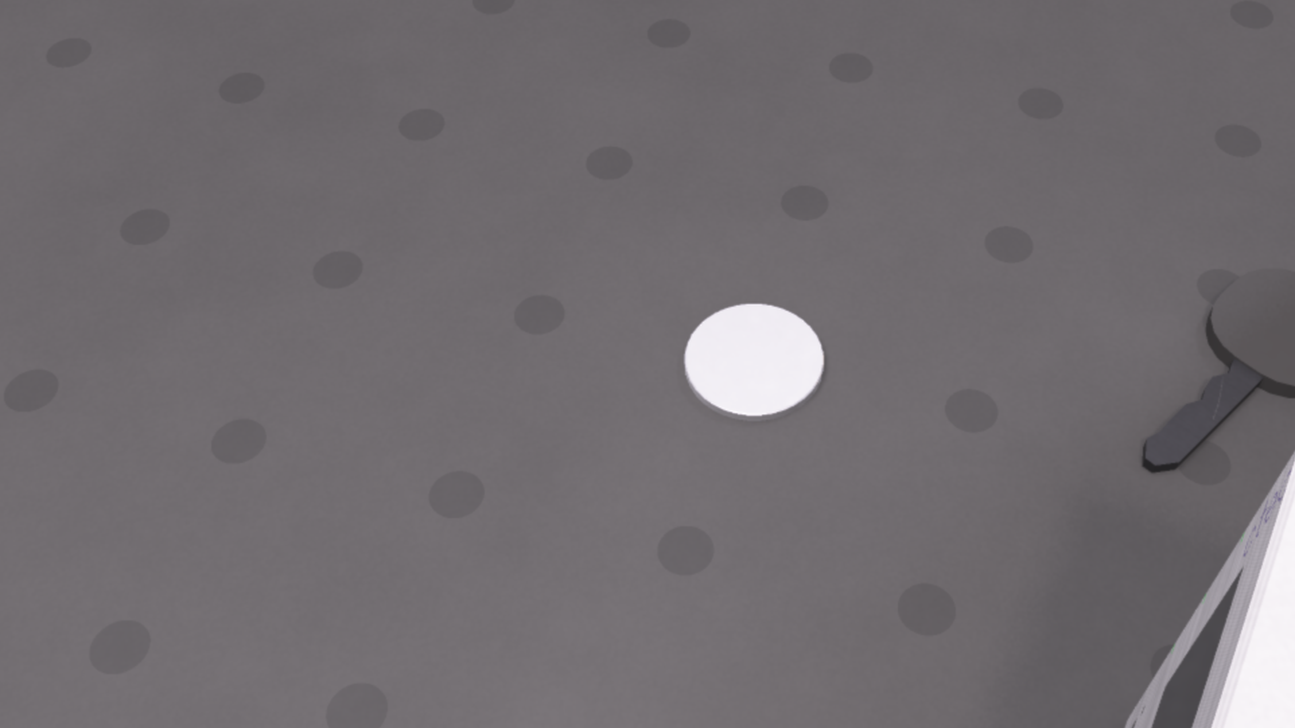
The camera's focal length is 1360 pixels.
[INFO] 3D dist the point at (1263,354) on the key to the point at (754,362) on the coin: 8 centimeters
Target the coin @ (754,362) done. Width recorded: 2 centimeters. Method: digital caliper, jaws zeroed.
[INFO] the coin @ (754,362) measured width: 2 centimeters
